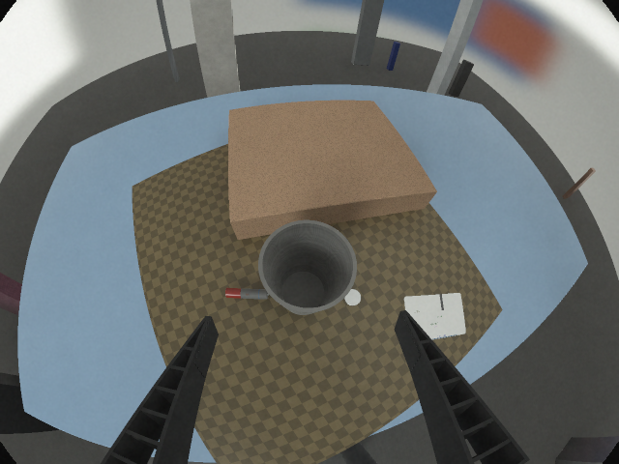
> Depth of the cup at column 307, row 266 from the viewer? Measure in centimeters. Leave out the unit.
23.8
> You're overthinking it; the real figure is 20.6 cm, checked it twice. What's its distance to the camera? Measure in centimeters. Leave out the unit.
20.6
